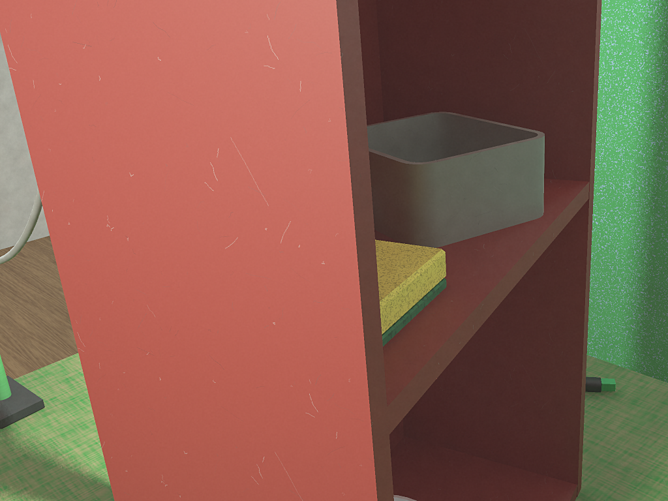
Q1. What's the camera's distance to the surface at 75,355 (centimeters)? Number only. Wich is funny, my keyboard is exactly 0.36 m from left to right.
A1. 106.8

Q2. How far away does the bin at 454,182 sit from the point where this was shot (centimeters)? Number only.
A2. 47.9

